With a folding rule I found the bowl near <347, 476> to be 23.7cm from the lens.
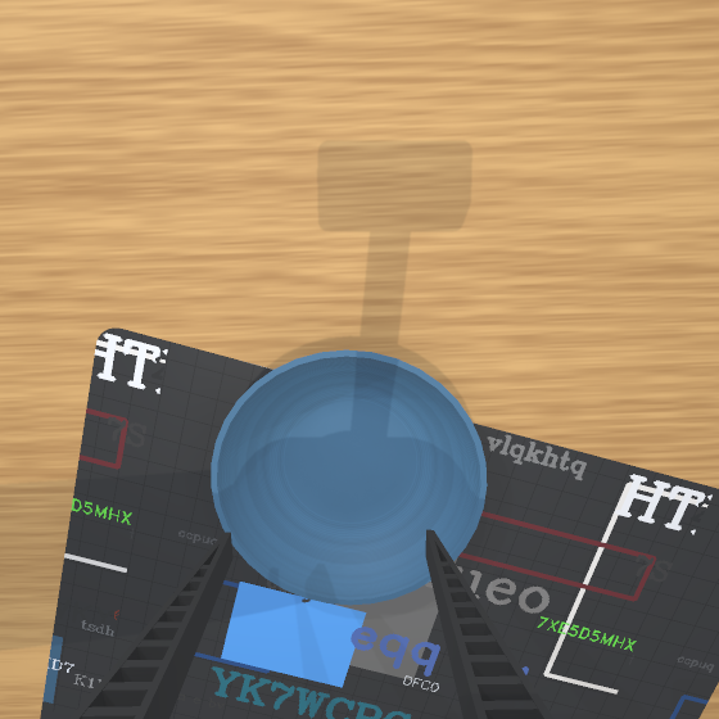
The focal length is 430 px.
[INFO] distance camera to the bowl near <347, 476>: 23.7cm
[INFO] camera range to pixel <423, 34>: 19.7cm
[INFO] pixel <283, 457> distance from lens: 23.5cm
